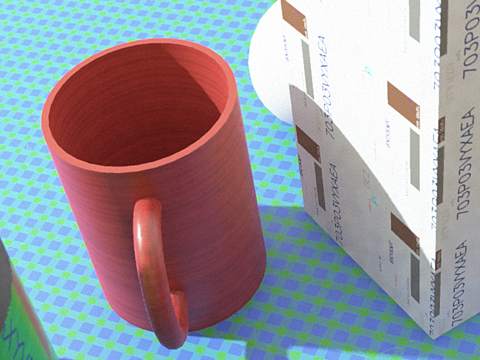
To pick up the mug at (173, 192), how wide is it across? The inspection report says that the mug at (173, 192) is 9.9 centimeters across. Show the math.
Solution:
Physical size = 9.9 cm, as given
There's nothing to calculate: the width is 9.9 cm.
